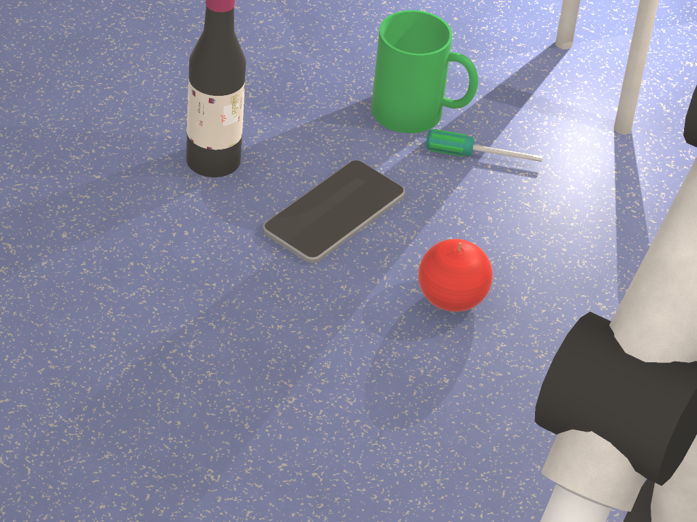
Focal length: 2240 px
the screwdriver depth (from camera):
2.48m.
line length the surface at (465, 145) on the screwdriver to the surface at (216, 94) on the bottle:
0.3m.
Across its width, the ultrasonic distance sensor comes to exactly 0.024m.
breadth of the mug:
0.11m.
